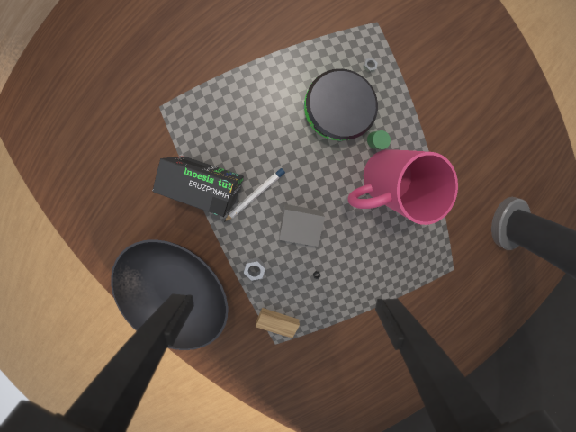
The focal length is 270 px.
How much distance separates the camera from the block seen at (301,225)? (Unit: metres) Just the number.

0.32

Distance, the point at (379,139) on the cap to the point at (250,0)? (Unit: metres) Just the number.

0.251

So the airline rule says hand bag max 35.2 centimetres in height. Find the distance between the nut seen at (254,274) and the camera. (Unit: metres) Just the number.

0.36

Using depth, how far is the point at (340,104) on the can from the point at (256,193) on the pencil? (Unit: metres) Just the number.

0.147

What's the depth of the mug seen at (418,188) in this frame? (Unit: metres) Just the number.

0.316

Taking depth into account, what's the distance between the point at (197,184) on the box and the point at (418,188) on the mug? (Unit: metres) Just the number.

0.261

